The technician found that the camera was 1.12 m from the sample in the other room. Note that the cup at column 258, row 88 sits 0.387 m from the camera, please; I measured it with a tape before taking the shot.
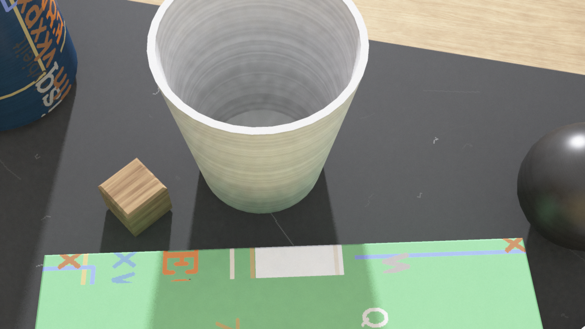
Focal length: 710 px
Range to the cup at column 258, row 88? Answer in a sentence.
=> The depth of the cup at column 258, row 88 is 0.387 m.
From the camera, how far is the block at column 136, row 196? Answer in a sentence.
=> The distance from the camera to the block at column 136, row 196 is 0.35 m.
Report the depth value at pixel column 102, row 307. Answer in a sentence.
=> The camera is separated from pixel column 102, row 307 by 0.306 m.
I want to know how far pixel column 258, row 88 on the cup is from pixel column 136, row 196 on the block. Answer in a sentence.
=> The 3D distance between pixel column 258, row 88 on the cup and pixel column 136, row 196 on the block comes to 0.09 m.
